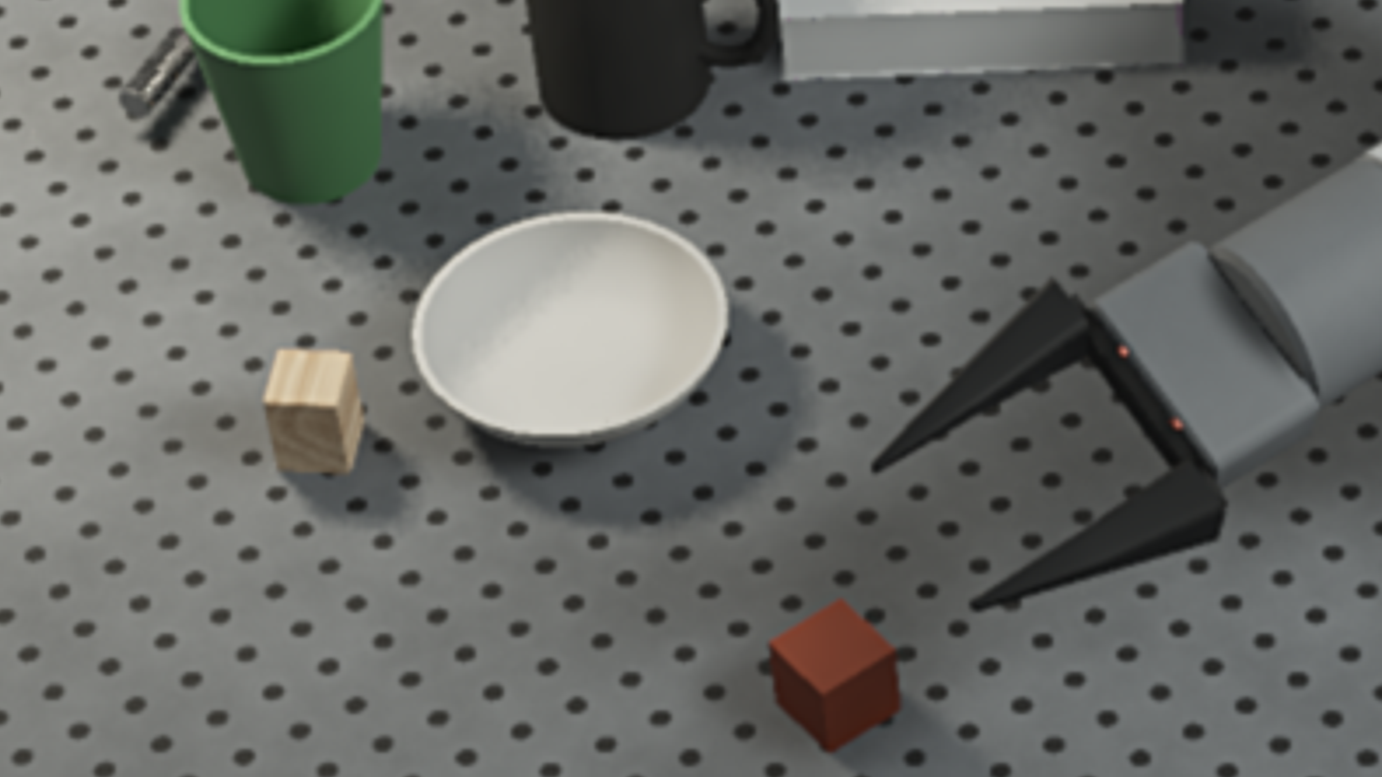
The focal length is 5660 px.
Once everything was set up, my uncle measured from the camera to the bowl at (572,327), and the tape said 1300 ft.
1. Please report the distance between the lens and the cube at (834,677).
7 ft
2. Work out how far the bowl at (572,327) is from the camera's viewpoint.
It looks closer to 7.6 ft, so I'd double-check that 1300 ft.
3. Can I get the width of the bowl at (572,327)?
0.4 ft
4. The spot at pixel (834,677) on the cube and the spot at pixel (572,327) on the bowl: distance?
0.8 ft
